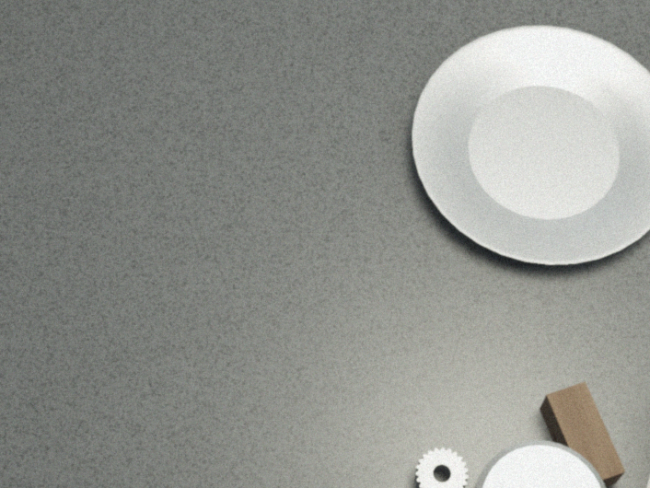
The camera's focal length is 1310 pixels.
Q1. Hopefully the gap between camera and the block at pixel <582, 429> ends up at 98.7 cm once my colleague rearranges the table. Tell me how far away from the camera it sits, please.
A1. 80.5 cm

